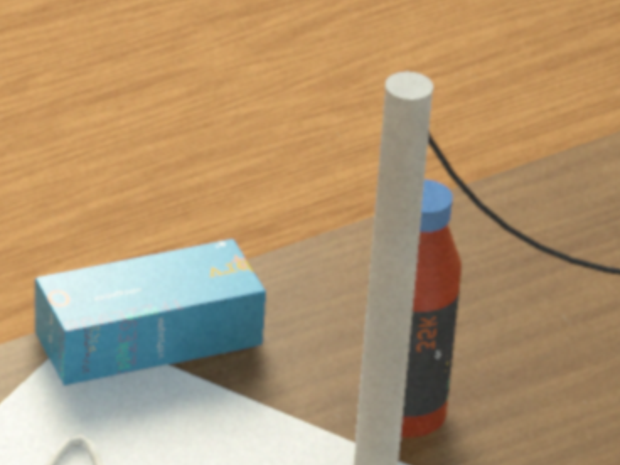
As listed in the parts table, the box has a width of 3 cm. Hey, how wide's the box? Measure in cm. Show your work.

Real size ≈ 3.0 cm, as given
Answer: 3.0 cm
